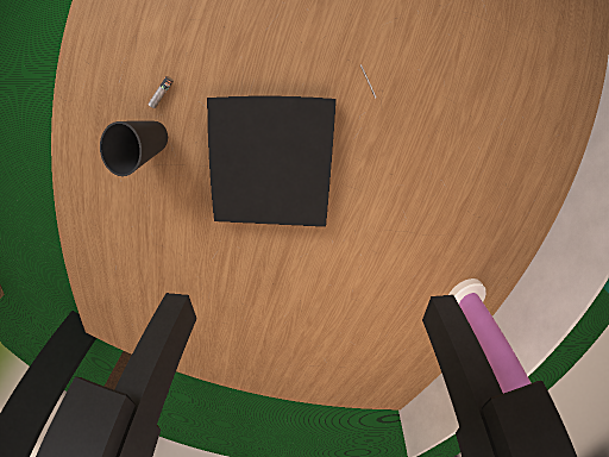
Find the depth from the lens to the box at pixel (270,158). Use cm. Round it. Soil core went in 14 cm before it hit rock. around 35 cm
